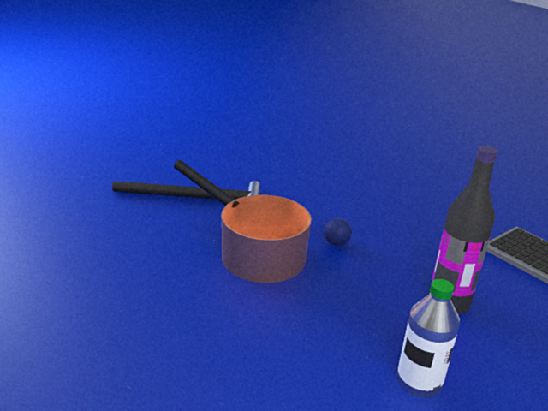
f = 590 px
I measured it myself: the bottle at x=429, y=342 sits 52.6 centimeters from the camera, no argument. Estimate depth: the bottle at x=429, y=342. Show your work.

Depth ≈ 52.6 cm, as given
There's nothing to calculate: the depth is 52.6 cm.
